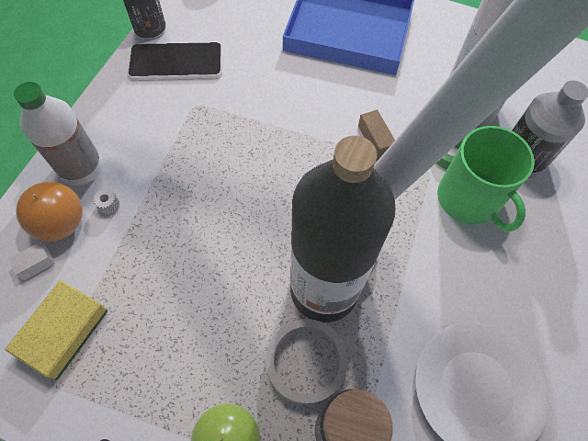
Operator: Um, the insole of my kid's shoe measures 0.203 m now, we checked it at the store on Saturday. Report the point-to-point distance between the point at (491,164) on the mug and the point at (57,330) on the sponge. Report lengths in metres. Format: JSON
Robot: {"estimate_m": 0.59}
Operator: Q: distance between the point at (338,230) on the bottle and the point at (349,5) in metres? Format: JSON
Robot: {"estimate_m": 0.593}
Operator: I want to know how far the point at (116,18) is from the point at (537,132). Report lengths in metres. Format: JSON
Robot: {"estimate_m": 1.614}
